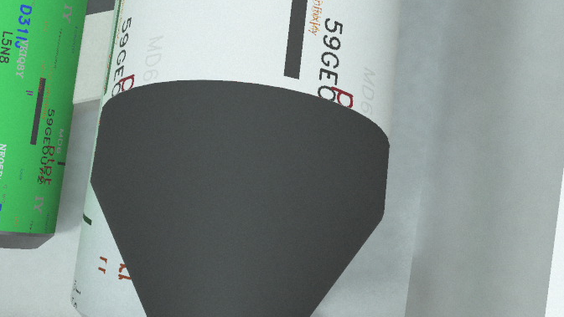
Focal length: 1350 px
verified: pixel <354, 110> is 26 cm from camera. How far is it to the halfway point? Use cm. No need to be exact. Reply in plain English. That would be 13 cm.
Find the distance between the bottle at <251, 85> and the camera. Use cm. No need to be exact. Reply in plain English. The depth is 25 cm.
